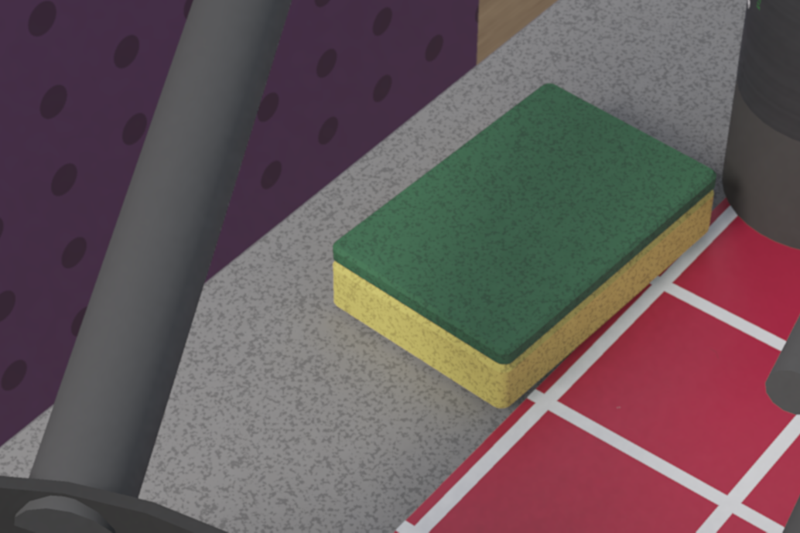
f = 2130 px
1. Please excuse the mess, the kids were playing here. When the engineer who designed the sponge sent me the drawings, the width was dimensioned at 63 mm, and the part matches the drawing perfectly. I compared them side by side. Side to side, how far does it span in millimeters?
It's 63 mm.
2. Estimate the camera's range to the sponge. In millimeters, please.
Depth: 554 mm.
